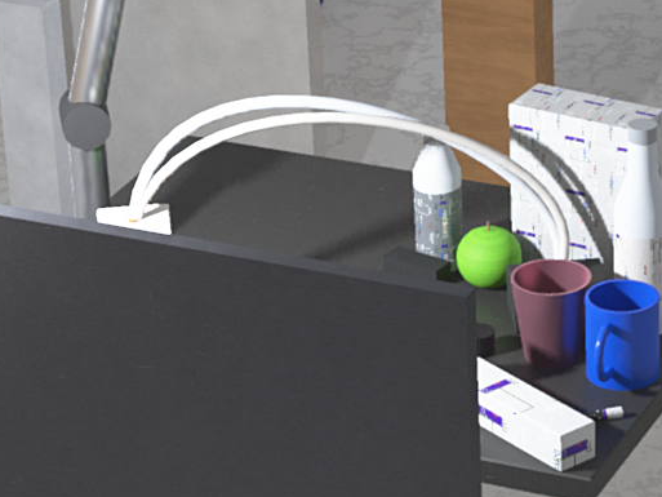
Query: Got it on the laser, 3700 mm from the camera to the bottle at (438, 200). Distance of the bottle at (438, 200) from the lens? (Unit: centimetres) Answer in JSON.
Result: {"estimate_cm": 370}
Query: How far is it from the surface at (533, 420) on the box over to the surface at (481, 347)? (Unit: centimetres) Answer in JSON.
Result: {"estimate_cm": 21}
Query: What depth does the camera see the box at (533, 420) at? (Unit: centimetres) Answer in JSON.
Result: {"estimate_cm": 336}
